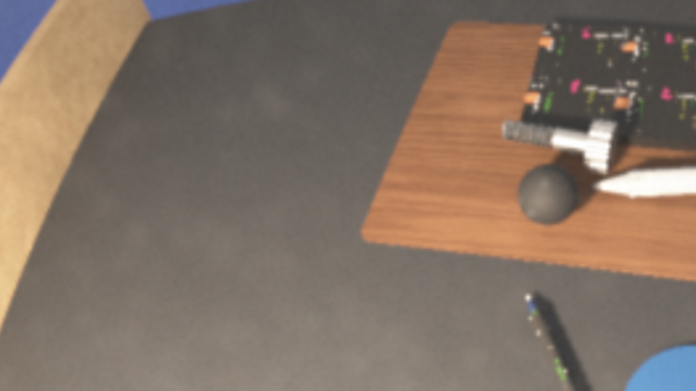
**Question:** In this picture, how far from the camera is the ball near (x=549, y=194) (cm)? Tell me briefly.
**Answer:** About 45.1 cm.

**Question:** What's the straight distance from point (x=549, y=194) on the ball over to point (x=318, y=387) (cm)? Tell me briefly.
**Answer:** Around 19.7 cm, point to point.

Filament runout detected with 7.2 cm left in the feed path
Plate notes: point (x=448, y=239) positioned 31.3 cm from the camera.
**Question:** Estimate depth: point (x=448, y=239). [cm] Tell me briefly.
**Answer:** It's 31.3 cm.

